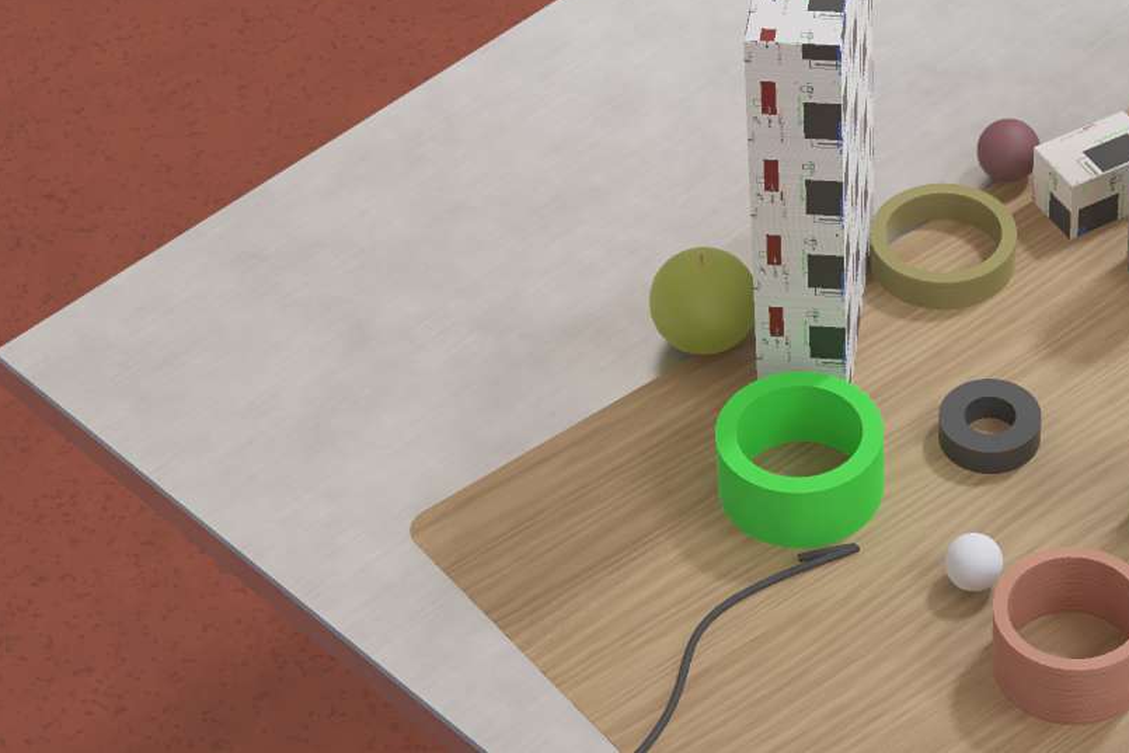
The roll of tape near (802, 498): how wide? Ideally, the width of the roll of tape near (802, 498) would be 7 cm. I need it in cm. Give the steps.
Distance from the camera ~ 199.2 cm
Opposite edges: (717, 459), (882, 459)
Size in pixels = 882 - 717 = 165 px
Focal length ~ 3370 px
Physical size = distance from the camera * size in pixels / focal length = 199.2 * 165 / 3370 = 9.8 cm
